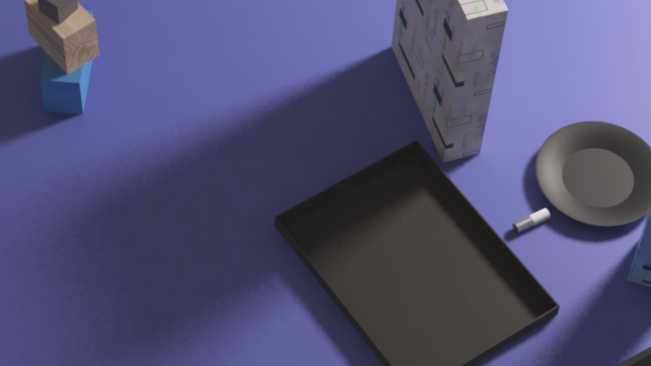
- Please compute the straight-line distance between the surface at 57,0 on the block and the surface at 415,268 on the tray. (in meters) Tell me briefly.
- Close to 0.57 m.
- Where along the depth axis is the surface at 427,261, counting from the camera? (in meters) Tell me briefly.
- Roughly 2.25 m from the viewpoint.
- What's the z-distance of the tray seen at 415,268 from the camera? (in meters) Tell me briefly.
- The tray seen at 415,268 sits about 2.24 m away.
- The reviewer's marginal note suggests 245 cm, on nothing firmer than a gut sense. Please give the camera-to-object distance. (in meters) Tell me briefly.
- I'd estimate 2.24 m.
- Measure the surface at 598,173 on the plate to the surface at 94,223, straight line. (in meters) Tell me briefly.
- About 0.67 m apart.
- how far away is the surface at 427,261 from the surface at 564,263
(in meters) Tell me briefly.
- Somewhere around 0.18 m.
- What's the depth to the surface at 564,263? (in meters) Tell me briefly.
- 2.26 m, roughly.
